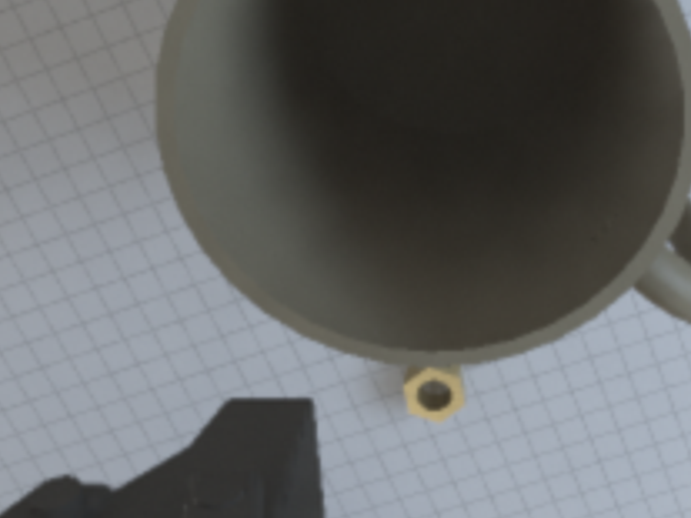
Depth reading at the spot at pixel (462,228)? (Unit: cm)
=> Seen from the camera, the spot at pixel (462,228) lies at a depth of 21.1 cm.
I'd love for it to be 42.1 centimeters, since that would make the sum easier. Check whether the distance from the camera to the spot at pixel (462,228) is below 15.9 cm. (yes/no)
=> No
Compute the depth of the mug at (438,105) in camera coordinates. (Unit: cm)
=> The depth of the mug at (438,105) is 26.1 cm.
